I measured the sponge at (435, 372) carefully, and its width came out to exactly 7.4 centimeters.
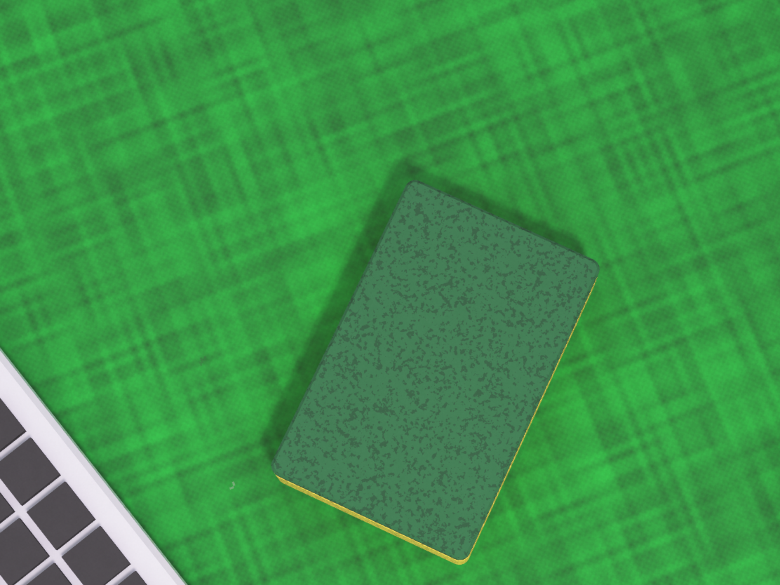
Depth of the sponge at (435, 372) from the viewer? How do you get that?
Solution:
Real span = 7.4 cm (given)
Edge pixels: (337, 325), (534, 416)
Span in pixels = √((534 − 337)² + (416 − 325)²) = 217 px
Focal length ≈ 1980 px
Depth = focal length × real span ÷ span in pixels = 1980 × 7.4 ÷ 217 = 67.5 cm
